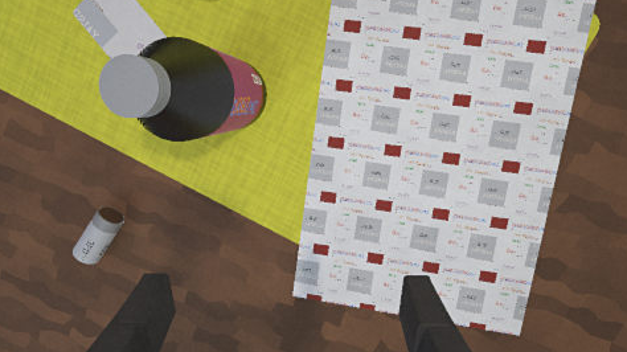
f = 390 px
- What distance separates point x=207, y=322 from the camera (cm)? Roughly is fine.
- Approximately 39 cm
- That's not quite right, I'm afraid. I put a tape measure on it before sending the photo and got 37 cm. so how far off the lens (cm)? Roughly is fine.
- 37 cm
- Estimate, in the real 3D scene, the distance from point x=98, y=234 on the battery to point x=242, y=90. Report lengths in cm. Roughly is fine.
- Approximately 20 cm
